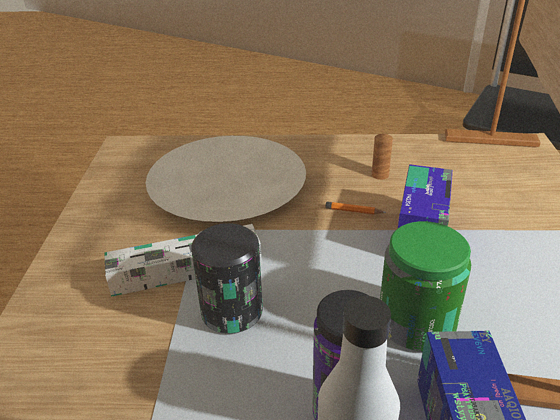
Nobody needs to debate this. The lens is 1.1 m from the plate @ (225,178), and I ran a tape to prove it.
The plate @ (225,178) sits 1.1 m from the camera.
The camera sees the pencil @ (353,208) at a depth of 1 m.
